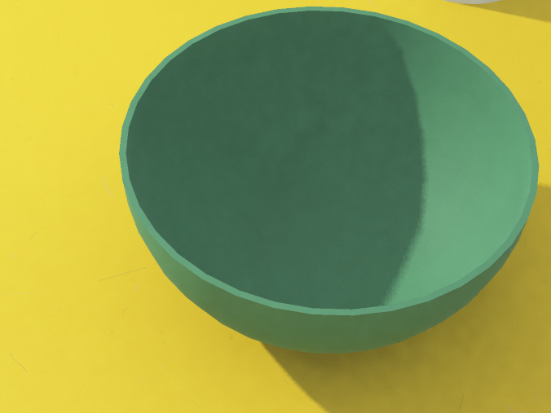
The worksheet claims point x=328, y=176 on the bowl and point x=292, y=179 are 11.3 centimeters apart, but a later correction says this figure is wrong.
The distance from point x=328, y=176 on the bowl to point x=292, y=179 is 1.8 centimeters.
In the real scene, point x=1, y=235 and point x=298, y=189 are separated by 14.7 centimeters, point to point.
